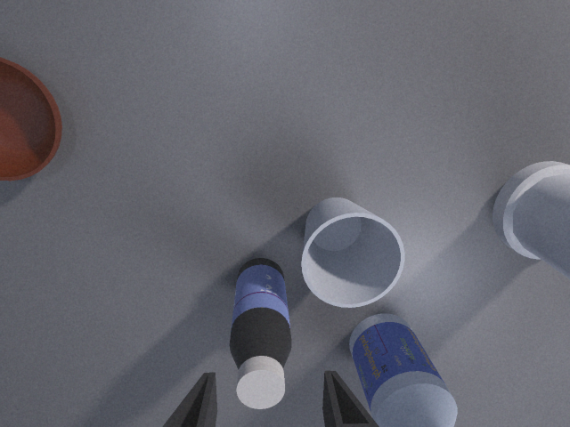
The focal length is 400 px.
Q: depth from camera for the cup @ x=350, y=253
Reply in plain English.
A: Along the camera's viewing axis, the cup @ x=350, y=253 is 36.6 centimetres out.
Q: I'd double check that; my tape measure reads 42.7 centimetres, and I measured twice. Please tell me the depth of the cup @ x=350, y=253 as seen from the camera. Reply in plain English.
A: The camera is separated from the cup @ x=350, y=253 by 42.7 centimetres.
